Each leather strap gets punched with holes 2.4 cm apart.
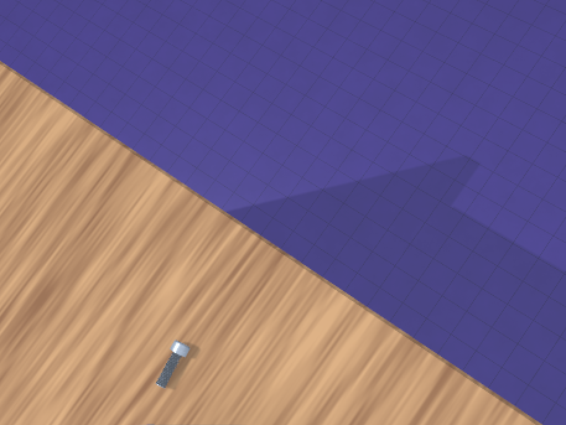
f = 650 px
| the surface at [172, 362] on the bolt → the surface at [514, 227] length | 101 cm |
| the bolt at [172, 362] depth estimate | 33 cm |
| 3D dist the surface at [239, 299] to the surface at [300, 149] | 101 cm |
